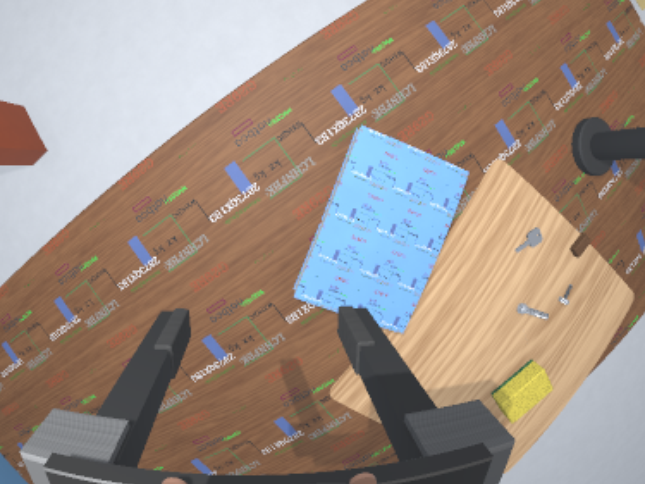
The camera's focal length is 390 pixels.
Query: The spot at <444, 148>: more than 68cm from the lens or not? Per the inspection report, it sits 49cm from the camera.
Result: No.
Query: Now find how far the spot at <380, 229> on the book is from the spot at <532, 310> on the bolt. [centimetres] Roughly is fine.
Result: 29cm
